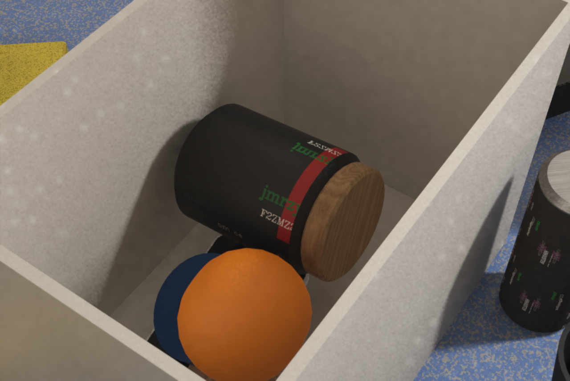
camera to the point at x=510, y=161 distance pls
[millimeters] 510 mm
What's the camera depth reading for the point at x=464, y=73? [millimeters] 553 mm
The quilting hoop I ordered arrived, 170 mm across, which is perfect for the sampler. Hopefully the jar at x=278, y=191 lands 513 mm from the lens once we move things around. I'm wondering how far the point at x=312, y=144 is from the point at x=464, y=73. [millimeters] 108 mm
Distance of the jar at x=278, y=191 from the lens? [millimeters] 515 mm
